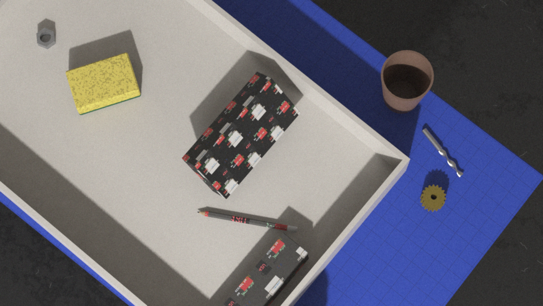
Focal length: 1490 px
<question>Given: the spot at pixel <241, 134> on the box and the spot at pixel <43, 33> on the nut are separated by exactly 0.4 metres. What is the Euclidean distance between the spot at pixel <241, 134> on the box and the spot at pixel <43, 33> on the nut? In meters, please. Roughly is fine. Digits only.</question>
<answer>0.4</answer>
